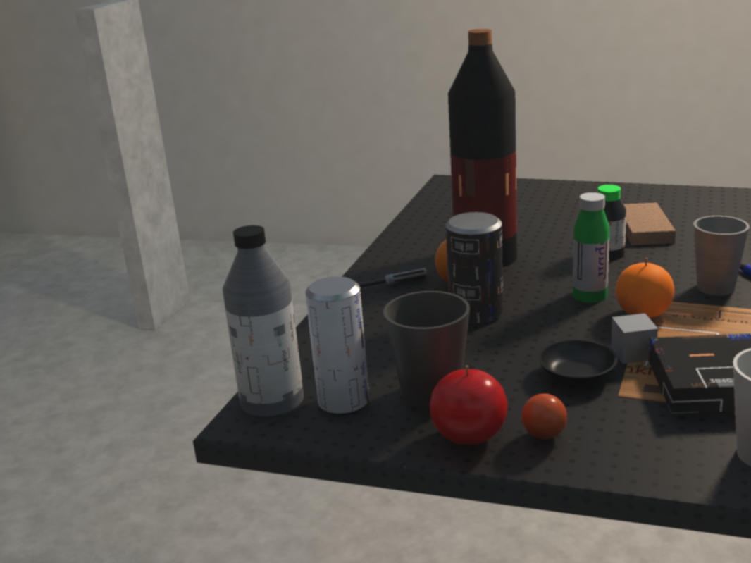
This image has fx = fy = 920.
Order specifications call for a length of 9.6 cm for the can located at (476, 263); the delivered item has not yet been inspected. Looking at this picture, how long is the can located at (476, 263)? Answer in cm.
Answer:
13.3
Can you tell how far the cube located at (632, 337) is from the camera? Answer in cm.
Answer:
99
